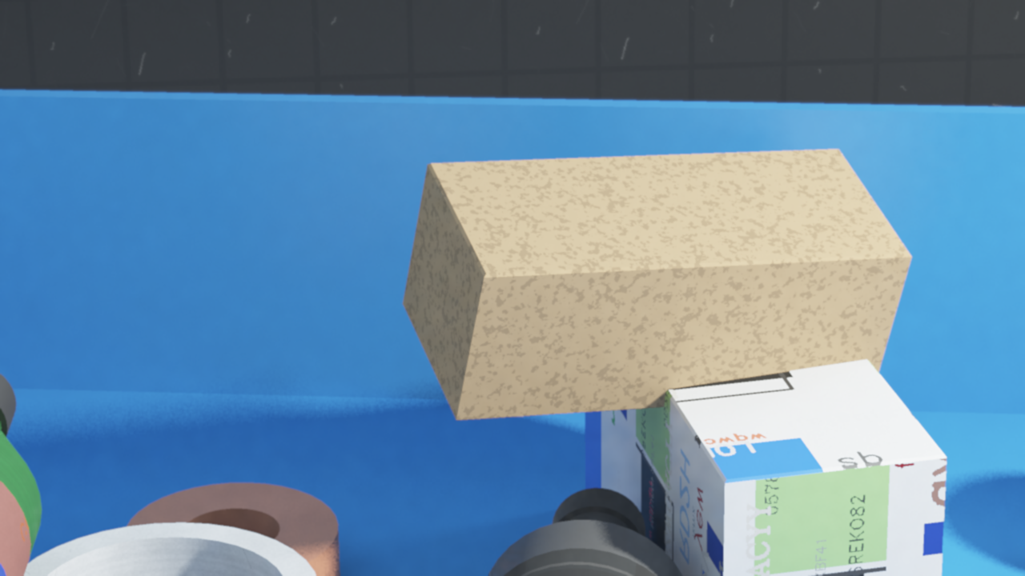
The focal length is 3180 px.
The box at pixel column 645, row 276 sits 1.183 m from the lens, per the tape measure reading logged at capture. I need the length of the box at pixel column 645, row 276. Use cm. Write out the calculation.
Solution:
Distance from the camera ≈ 118.3 cm (as stated)
Edge pixels: (404, 293), (906, 275)
Span in pixels = √((906 − 404)² + (293 − 275)²) = 502 px
Physical span = distance from the camera × span in pixels / focal length = 118.3 × 502 / 3180 = 18.7 cm
